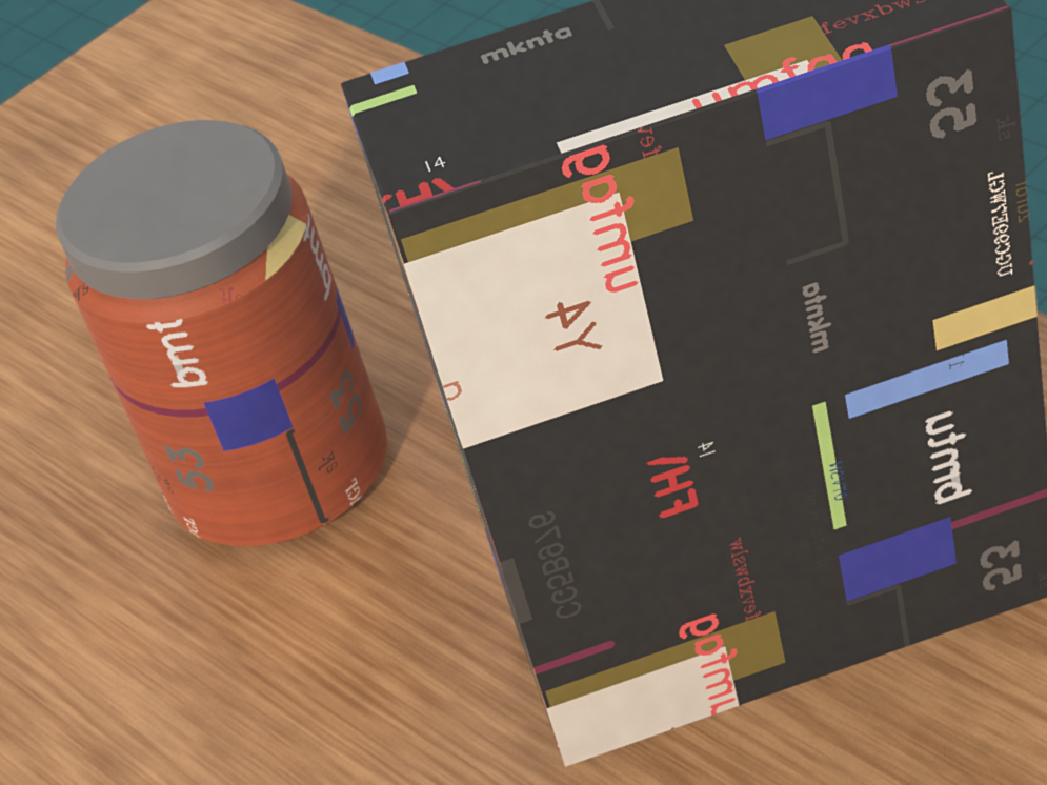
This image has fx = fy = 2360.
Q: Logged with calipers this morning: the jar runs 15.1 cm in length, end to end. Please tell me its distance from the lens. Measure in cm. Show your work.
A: Real size = 15.1 cm, as given
Edge pixels: (140, 133), (311, 531)
Size in the image = sqrt((311 - 140)**2 + (531 - 133)**2) = 433 px
Distance = focal length * real size / size in the image = 2360 * 15.1 / 433 = 82.3 cm
